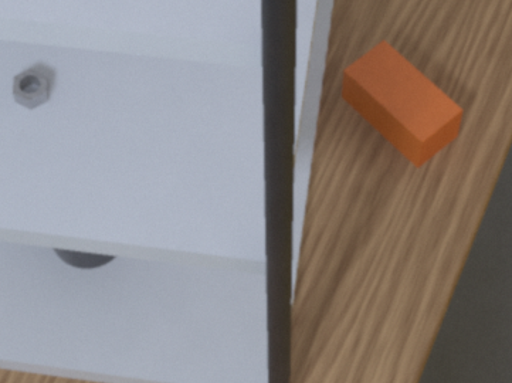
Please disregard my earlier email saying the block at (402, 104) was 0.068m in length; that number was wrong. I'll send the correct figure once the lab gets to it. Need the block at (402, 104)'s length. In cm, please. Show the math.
Distance from the camera ≈ 102.5 cm
Opposite edges: (356, 61), (446, 145)
Apparent size = √((446 - 356)² + (145 - 61)²) = 123 px
Focal length ≈ 1410 px
Real size = distance from the camera × apparent size / focal length = 102.5 × 123 / 1410 = 8.9 cm
